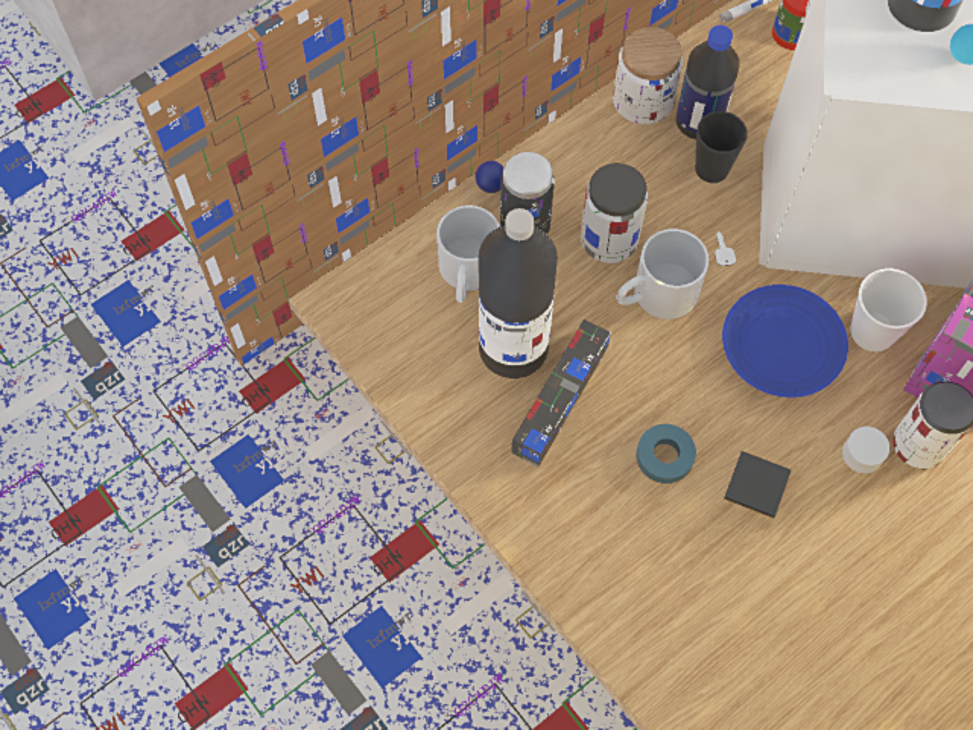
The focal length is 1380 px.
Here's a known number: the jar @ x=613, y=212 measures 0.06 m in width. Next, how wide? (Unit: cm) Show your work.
Real span = 6.0 cm (your figure)
So the width is 6.0 cm.
